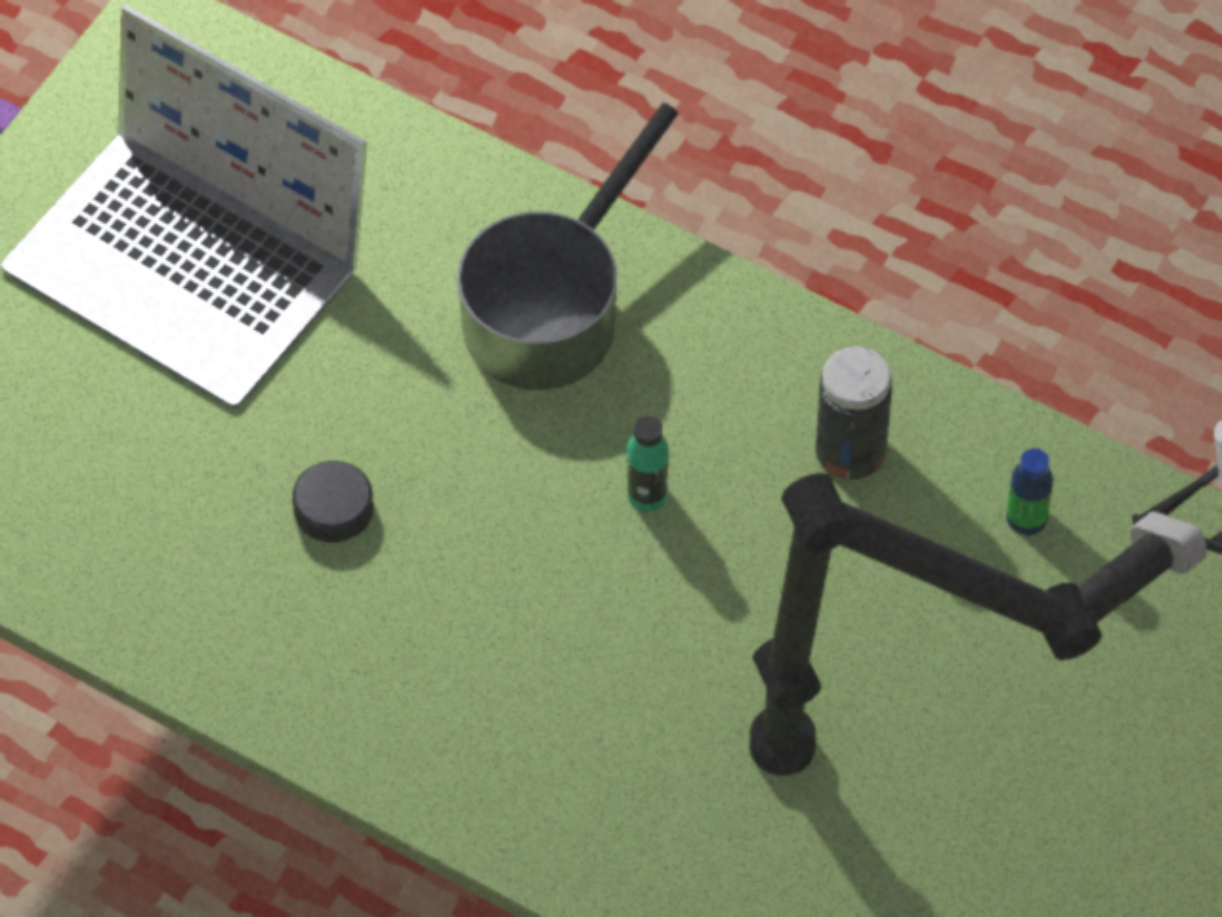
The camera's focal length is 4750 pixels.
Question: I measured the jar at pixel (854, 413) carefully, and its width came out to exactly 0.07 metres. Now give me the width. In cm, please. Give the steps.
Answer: Real size = 7.0 cm, as given
So the width is 7.0 cm.
